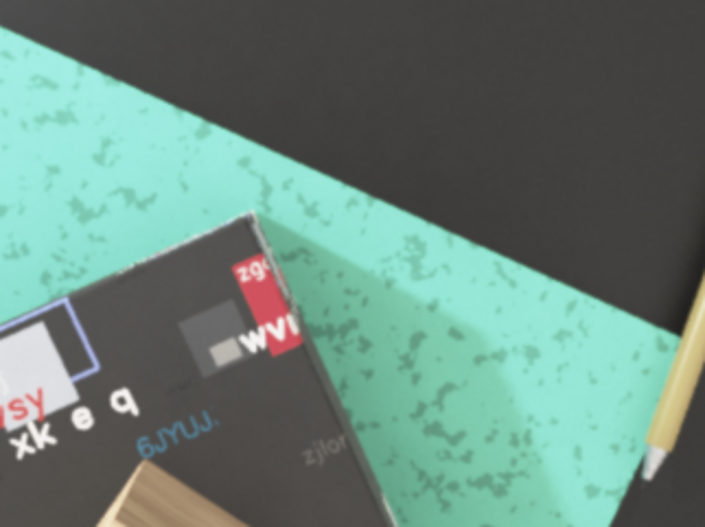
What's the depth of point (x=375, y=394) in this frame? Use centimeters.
Its depth is about 25.5 cm.
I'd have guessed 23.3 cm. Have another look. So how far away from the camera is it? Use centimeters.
Roughly 25.5 cm from the viewpoint.
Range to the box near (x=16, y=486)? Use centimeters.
Roughly 21.5 cm from the viewpoint.
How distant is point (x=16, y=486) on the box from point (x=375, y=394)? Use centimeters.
approx 9.2 cm
